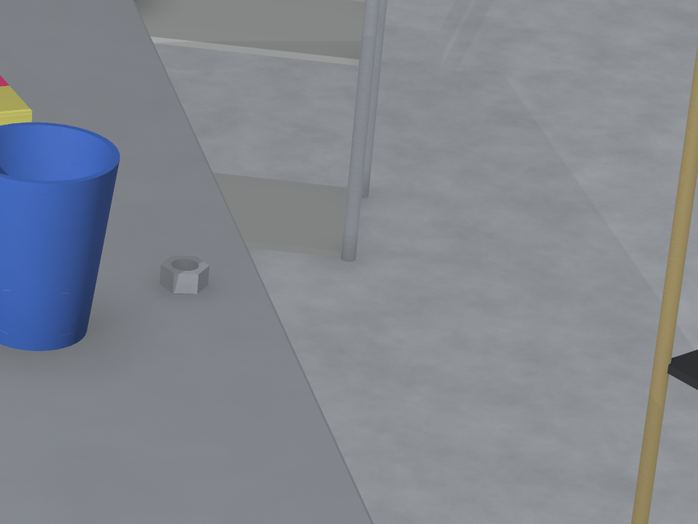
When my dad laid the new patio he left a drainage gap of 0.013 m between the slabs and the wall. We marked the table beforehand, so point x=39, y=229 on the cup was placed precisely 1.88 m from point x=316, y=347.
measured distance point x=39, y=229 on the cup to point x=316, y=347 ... 1.88 m.
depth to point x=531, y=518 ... 3.07 m.
